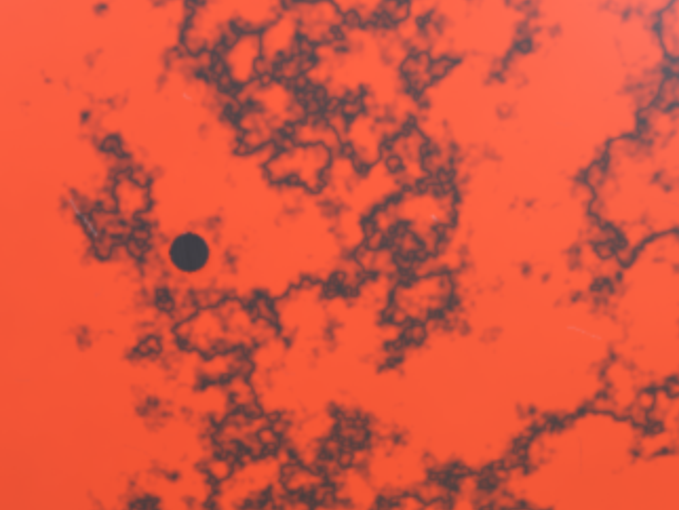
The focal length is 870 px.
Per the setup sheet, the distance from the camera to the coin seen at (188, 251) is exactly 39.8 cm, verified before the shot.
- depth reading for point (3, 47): 37.5 cm.
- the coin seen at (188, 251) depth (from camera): 39.8 cm.
